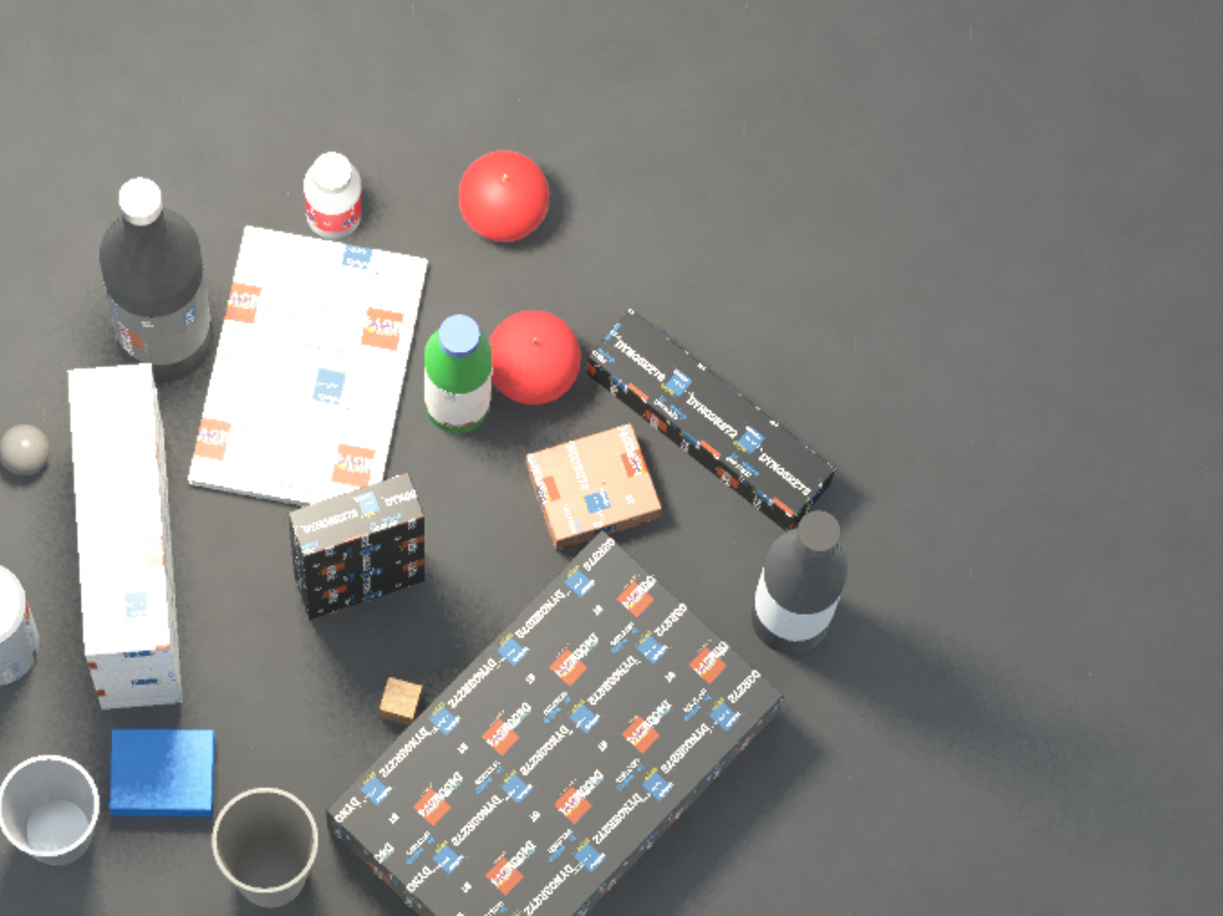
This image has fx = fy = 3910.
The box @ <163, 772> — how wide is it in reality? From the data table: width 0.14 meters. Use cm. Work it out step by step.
Physical span = 14.0 cm (given)
There's nothing to calculate: the width is 14.0 cm.
